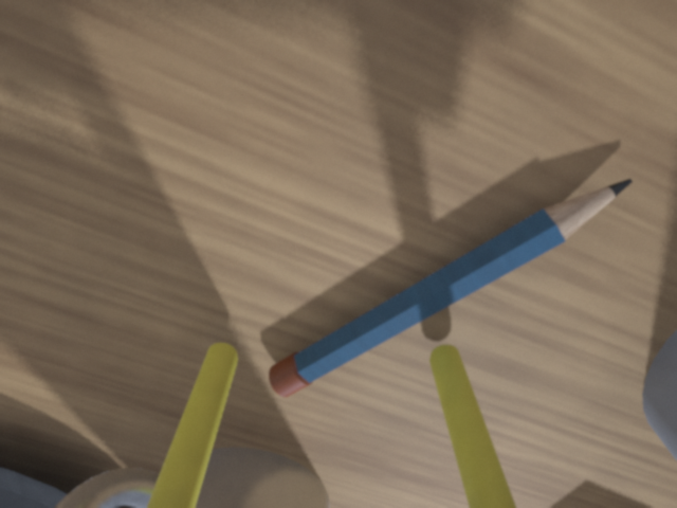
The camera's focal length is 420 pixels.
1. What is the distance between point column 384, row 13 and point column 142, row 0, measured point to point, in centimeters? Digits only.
5
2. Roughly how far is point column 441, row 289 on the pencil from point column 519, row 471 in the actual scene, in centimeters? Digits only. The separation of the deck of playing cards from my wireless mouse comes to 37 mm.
9.4
